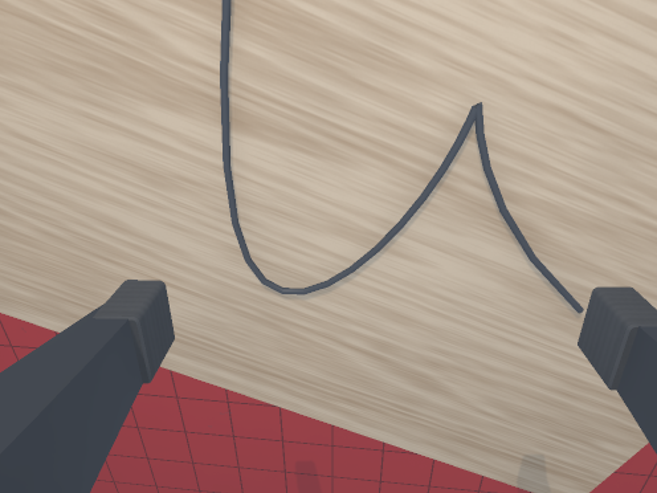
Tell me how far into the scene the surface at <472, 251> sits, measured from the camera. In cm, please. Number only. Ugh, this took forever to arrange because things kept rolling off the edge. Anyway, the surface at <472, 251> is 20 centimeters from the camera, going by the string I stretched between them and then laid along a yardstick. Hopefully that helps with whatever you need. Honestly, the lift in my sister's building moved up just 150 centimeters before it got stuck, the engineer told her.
20
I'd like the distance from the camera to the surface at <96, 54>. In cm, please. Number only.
17.8
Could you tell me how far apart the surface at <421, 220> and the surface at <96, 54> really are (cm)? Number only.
14.5
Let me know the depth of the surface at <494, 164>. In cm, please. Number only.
17.9
